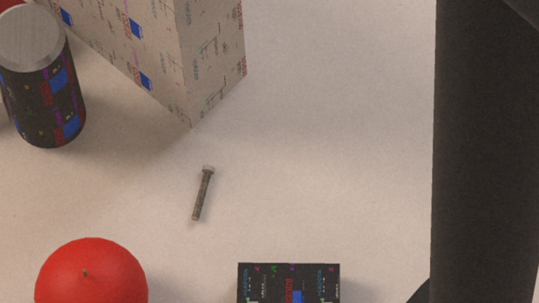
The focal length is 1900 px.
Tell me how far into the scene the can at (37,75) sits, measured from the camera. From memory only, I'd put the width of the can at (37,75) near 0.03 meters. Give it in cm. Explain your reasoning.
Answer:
Real span ≈ 5.1 cm
Opposite edges: (3, 88), (73, 64)
Span in the image = sqrt((73 - 3)^2 + (88 - 64)^2) = 74 px
Distance from the camera = focal length * real span / span in the image = 1900 * 5.1 / 74 = 130.9 cm
